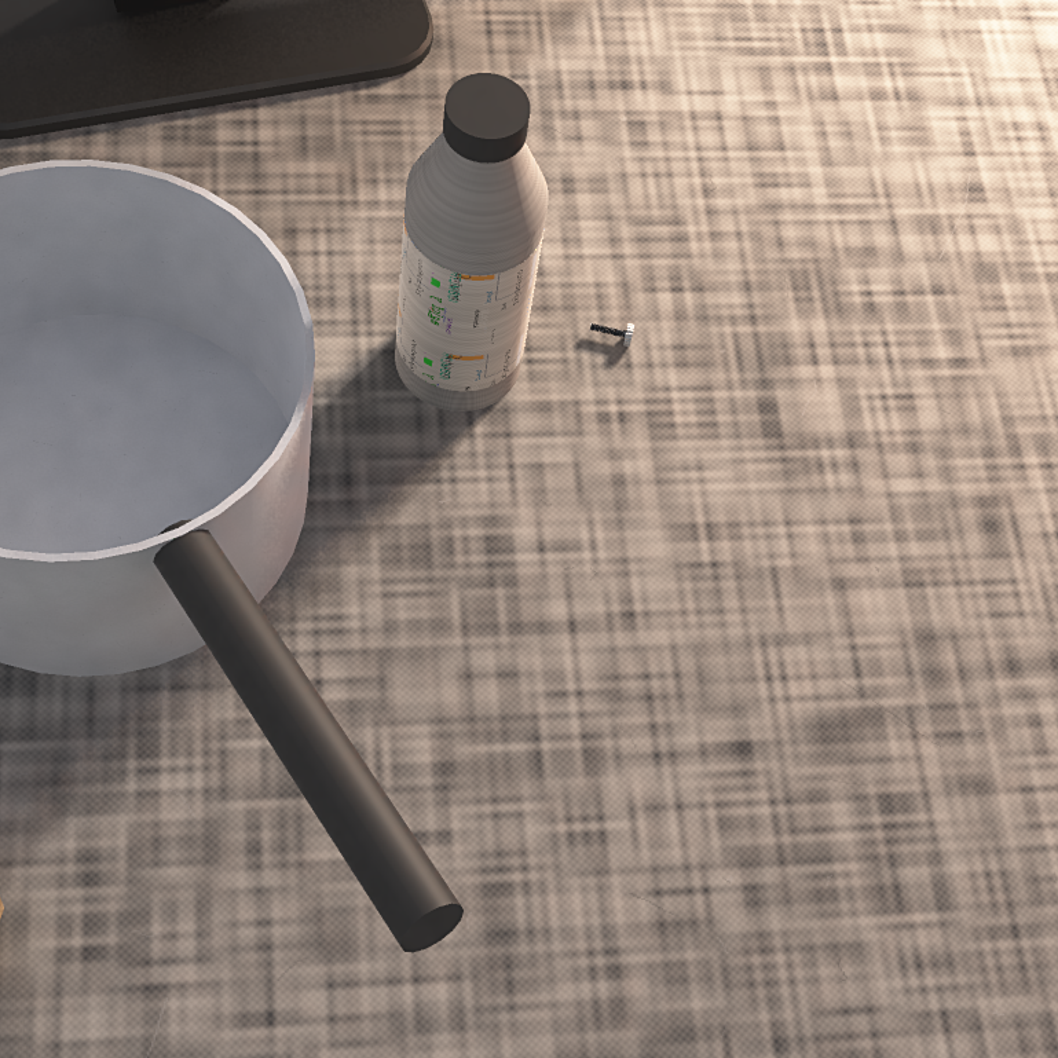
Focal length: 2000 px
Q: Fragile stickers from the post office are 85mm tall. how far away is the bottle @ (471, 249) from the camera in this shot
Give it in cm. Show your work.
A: Real span ≈ 5.0 cm
Opposite edges: (403, 236), (539, 247)
Span in pixels = √((539 − 403)² + (247 − 236)²) = 136 px
Distance = focal length × real span ÷ span in pixels = 2000 × 5.0 ÷ 136 = 73.5 cm
